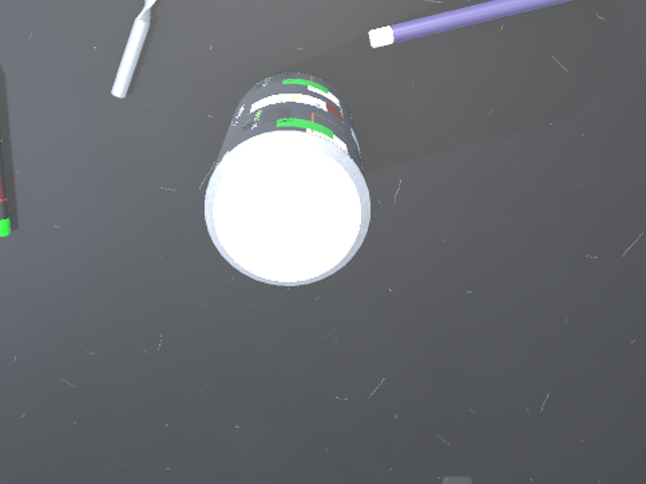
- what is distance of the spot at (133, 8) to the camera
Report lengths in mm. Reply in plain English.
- Looks like 373 mm.
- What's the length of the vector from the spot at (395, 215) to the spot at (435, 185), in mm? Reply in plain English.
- It's about 28 mm.
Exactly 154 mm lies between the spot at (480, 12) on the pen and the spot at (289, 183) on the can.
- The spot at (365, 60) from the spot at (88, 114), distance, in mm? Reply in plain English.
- I get 151 mm.
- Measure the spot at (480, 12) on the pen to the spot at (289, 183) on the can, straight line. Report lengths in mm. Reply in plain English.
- 154 mm
